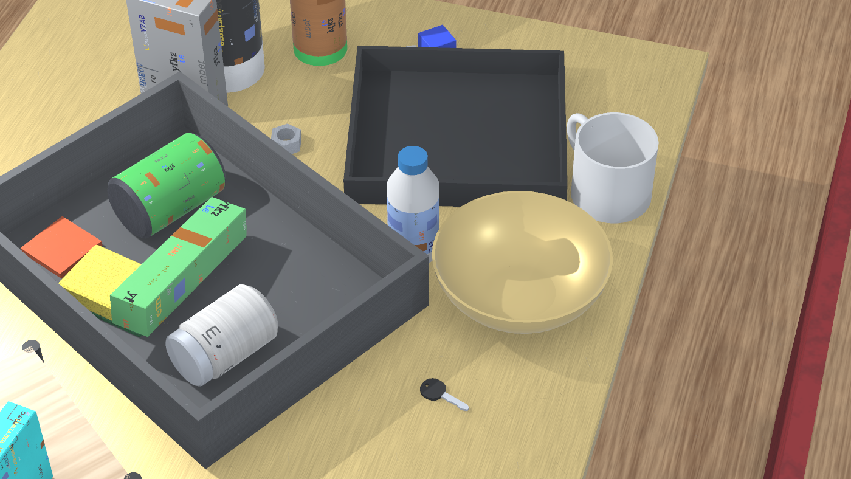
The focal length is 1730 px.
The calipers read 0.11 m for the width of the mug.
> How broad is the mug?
0.11 m
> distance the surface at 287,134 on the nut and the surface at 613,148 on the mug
I get 0.47 m.
